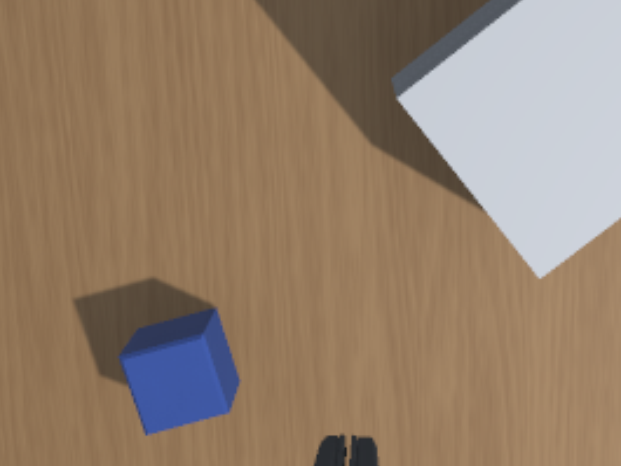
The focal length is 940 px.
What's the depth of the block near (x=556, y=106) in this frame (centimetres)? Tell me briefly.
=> Estimated at 21.1 centimetres.
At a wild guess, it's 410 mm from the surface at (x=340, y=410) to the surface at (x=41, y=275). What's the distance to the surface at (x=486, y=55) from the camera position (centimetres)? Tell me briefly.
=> About 20.9 centimetres from the camera.
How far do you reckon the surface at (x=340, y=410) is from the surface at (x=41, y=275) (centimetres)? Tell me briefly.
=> Somewhere around 9.7 centimetres.
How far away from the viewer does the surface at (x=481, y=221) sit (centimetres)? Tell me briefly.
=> 27.5 centimetres.
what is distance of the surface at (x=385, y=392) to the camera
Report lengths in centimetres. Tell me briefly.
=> Looks like 28.9 centimetres.
